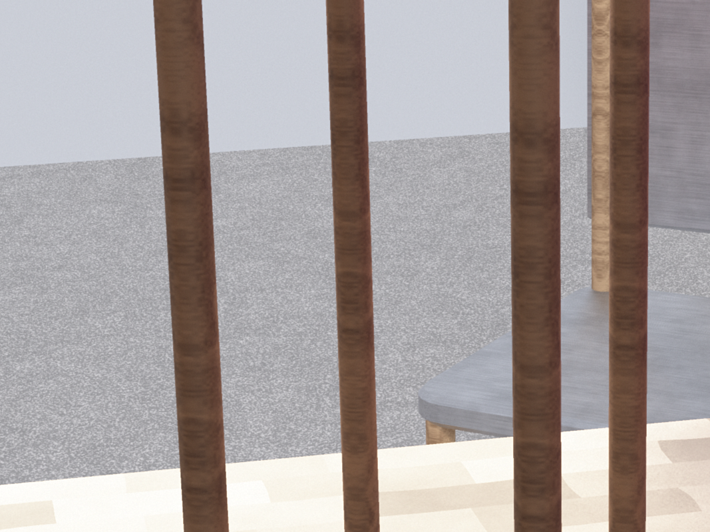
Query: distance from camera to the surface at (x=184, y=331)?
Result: 40.3 cm.
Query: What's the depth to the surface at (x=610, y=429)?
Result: 50.1 cm.
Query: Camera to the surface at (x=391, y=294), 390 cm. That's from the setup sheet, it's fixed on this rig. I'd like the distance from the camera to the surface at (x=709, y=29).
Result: 211.9 cm.
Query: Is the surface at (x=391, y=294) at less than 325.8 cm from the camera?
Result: No.
